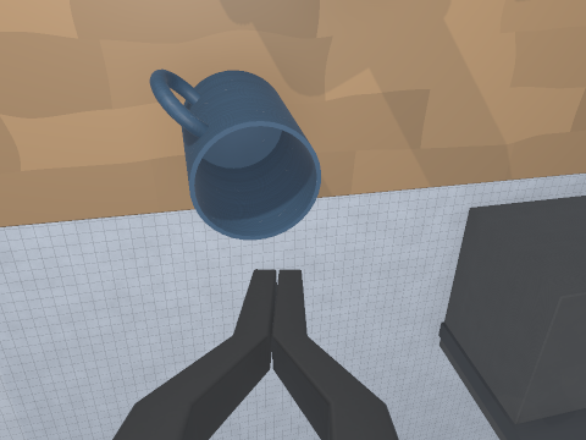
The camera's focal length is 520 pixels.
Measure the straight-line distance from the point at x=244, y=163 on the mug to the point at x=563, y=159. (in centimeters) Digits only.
31.7
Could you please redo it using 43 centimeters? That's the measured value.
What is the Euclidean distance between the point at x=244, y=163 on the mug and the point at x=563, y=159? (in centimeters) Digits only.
43
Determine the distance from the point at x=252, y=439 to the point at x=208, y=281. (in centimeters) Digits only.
101.1
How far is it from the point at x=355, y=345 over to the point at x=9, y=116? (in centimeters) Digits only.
208.7
